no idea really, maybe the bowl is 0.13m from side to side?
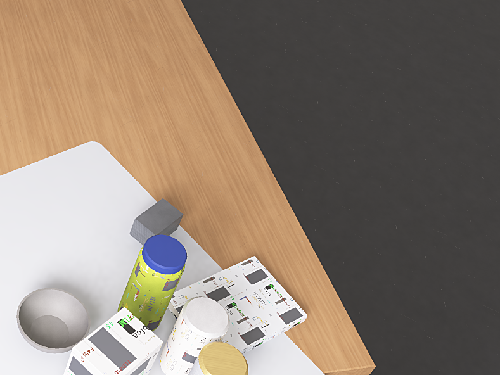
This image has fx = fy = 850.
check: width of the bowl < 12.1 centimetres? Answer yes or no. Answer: yes
